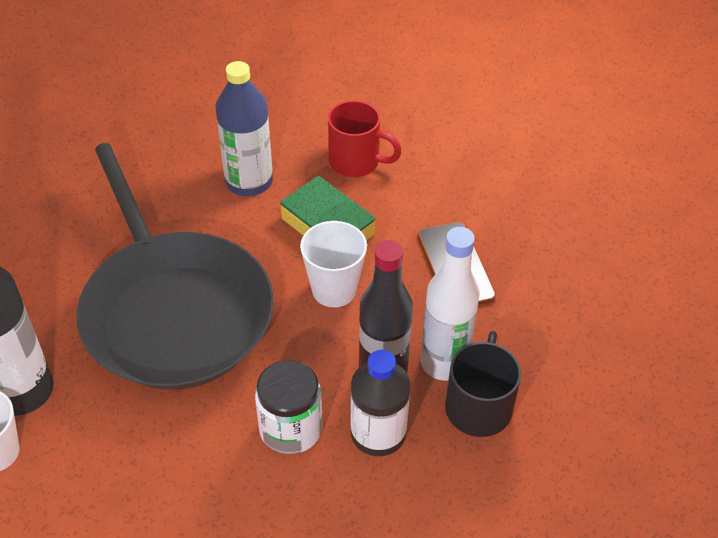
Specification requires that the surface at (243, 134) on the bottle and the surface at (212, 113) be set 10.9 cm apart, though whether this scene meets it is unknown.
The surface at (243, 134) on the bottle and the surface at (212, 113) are 22 cm apart.
